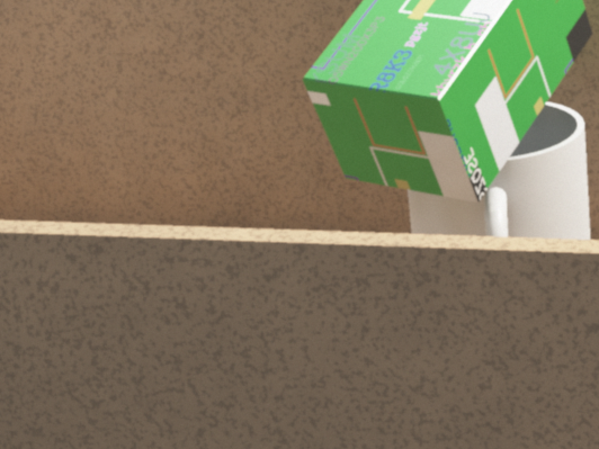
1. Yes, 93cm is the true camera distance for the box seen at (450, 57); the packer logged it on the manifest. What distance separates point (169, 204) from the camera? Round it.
roughly 120cm
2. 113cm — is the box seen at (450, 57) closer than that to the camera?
yep
